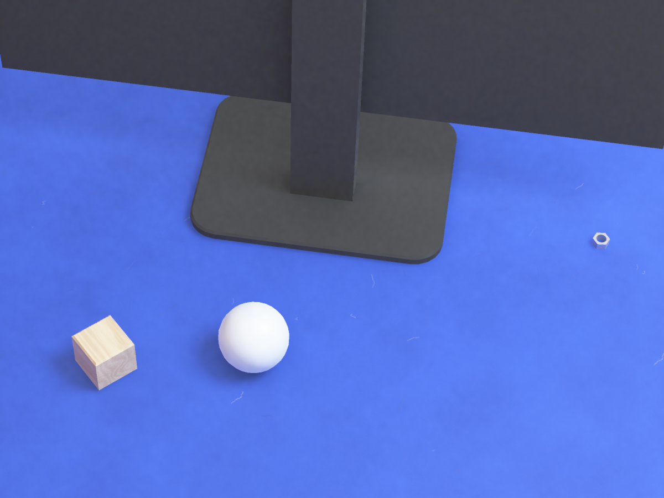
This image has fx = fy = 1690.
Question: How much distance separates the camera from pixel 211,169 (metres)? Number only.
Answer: 1.49

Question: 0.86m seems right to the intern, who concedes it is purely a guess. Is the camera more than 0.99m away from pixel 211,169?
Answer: Yes.

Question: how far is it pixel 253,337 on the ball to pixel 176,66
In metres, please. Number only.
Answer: 0.25

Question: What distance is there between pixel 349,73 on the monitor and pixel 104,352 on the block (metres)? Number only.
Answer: 0.29

